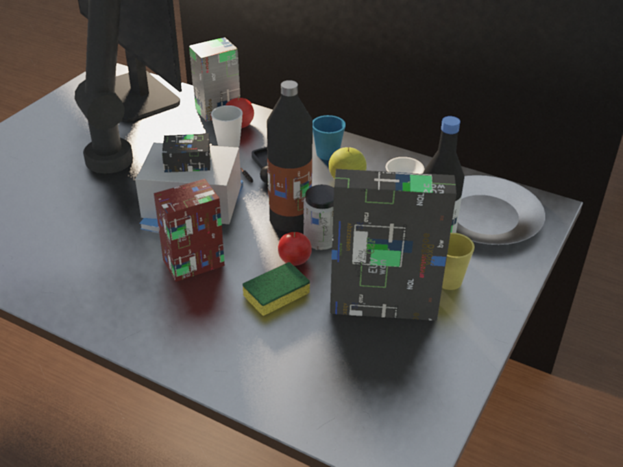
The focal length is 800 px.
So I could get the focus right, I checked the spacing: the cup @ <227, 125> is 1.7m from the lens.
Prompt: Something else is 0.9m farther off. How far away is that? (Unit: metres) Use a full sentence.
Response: That would be 2.6m.

